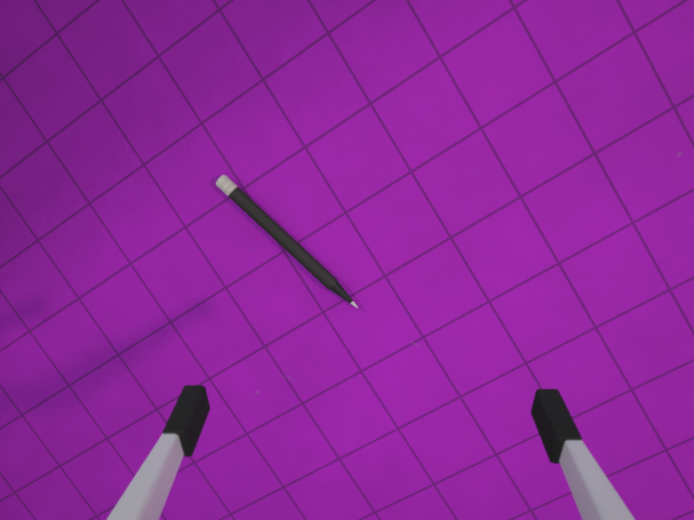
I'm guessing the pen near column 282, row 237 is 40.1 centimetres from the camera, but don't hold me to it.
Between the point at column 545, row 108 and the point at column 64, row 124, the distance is 31.8 centimetres.
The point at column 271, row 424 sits 34.3 centimetres from the camera.
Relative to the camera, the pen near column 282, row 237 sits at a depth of 30.7 centimetres.
